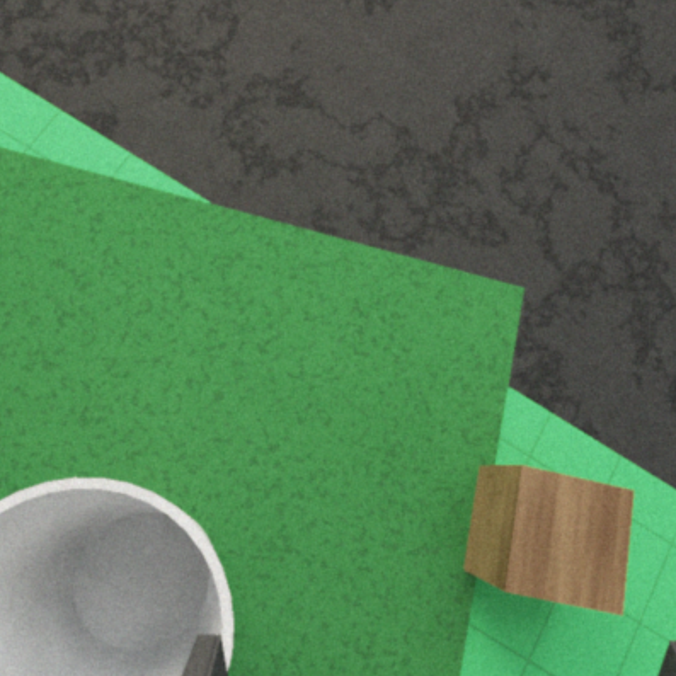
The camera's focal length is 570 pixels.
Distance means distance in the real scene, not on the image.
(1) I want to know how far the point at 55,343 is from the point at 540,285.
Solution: 110.2 centimetres
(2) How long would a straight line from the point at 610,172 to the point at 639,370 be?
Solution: 45.6 centimetres
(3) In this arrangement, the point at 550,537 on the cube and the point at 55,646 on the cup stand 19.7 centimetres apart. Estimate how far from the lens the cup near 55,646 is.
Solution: 21.6 centimetres
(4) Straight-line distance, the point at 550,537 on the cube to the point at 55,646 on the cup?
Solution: 19.7 centimetres
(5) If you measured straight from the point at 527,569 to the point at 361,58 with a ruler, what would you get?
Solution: 128.5 centimetres
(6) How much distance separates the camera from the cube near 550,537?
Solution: 22.4 centimetres
